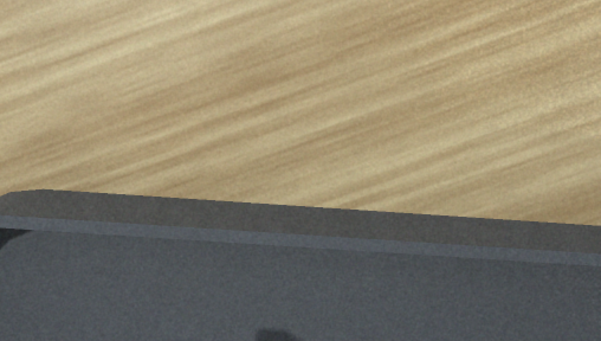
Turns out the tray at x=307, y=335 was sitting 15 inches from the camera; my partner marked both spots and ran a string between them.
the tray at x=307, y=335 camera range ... 15 inches
